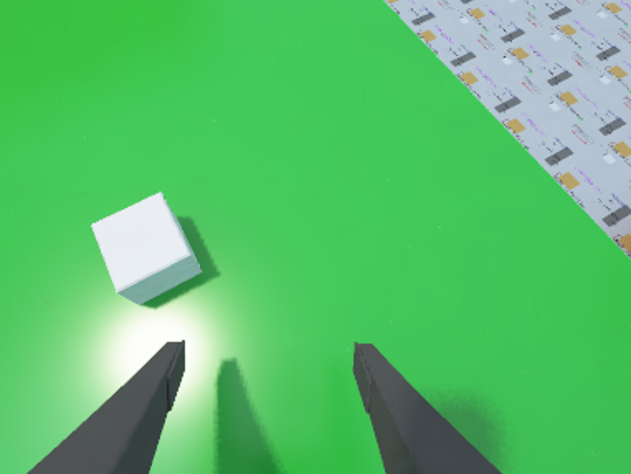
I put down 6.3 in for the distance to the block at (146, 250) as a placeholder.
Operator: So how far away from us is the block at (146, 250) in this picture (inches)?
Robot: roughly 8.3 in
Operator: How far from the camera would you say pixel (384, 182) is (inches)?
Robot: roughly 10.9 in
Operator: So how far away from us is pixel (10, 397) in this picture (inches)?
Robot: roughly 8.4 in
